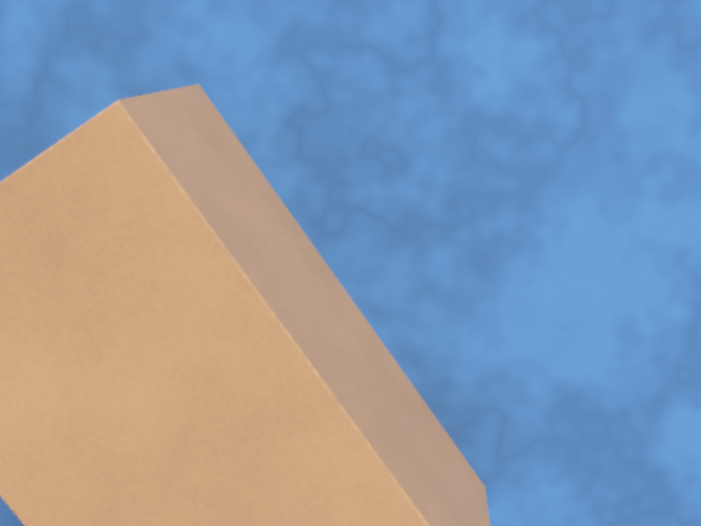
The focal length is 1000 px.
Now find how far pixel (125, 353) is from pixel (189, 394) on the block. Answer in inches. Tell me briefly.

Approximately 0.5 inches.

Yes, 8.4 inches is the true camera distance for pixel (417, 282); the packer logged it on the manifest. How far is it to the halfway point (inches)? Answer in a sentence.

That would be 4.2 inches.

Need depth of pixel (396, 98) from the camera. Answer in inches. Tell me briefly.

8.1 inches from the camera.

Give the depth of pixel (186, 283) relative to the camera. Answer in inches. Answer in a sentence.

That's 6.3 inches.

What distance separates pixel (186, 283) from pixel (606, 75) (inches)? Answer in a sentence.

It comes to 3.8 inches.

